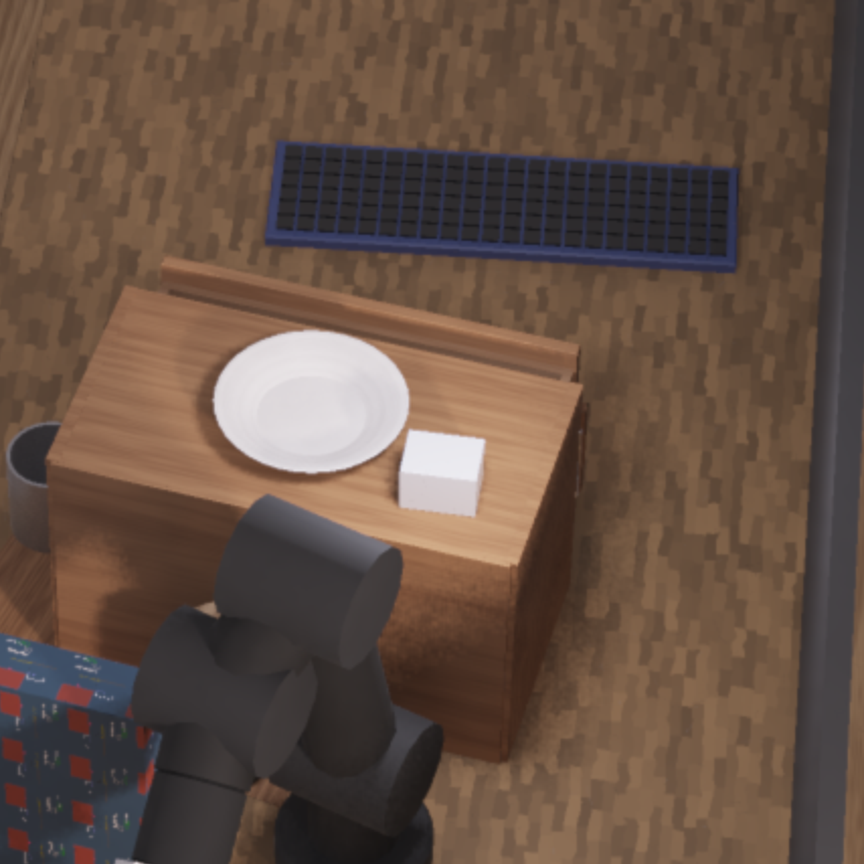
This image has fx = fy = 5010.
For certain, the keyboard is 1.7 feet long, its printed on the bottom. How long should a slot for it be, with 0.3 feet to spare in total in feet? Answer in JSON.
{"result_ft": 2}

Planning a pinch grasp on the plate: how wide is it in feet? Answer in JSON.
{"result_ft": 0.6}

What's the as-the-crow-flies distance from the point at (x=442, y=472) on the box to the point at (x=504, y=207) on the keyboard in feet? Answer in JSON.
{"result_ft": 2.6}

